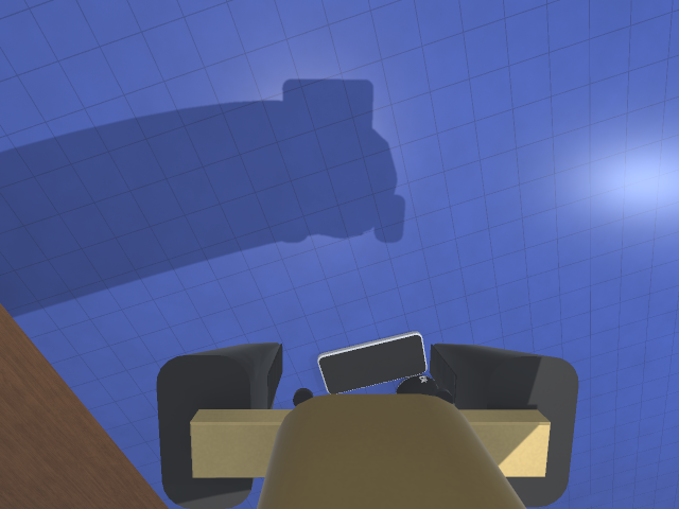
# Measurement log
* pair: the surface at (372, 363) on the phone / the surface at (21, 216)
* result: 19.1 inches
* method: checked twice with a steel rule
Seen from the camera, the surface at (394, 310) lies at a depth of 17.3 inches.
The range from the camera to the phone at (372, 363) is 18 inches.
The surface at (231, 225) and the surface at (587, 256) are 19.3 inches apart.
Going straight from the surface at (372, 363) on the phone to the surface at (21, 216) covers 19.1 inches.
